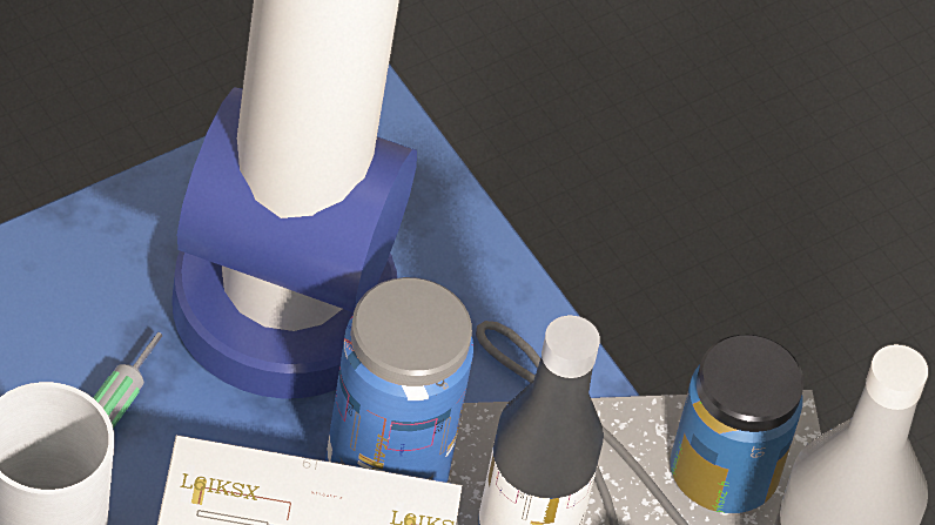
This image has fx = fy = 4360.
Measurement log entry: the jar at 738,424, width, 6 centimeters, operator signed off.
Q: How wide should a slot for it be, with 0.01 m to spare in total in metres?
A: 0.07 m.
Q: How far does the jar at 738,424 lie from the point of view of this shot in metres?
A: 2.34 m.
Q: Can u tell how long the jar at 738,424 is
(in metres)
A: 0.1 m.
